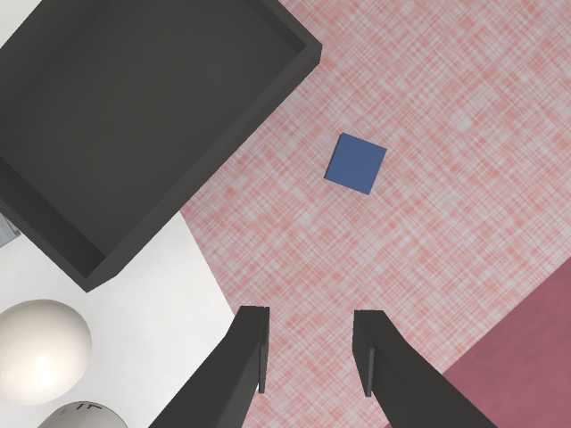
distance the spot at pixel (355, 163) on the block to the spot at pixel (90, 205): 17.2 centimeters
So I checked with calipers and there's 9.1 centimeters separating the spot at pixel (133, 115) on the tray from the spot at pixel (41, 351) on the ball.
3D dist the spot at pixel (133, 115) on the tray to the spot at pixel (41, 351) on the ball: 9.1 centimeters
